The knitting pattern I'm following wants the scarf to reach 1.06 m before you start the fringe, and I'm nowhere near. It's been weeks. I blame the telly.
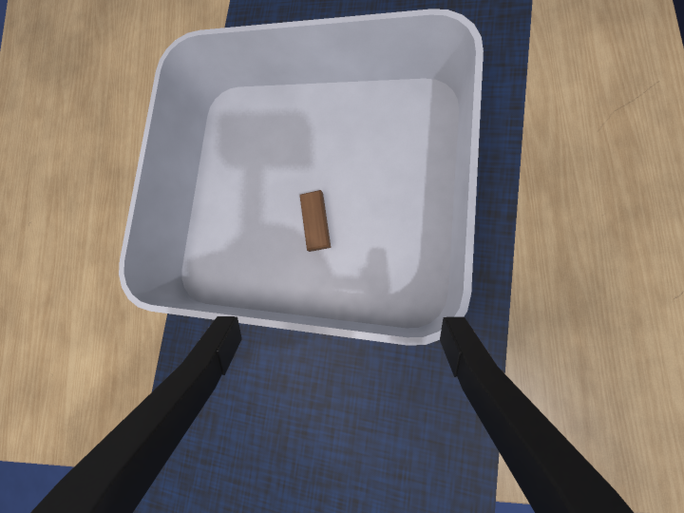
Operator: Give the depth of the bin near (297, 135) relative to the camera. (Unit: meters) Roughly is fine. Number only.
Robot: 0.28
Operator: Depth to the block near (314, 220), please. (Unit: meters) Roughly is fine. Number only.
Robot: 0.25
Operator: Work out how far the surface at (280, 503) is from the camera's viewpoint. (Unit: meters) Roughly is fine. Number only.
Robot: 0.24
